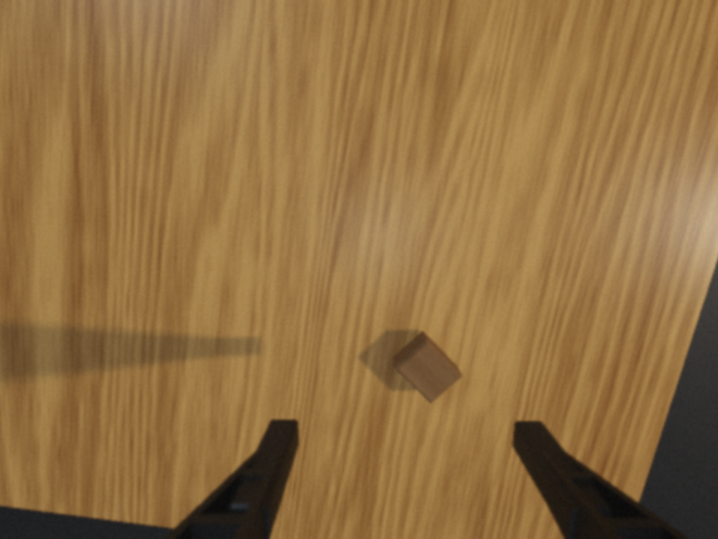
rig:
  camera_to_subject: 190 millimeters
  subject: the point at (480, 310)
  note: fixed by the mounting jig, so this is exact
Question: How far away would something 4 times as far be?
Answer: 760 millimeters

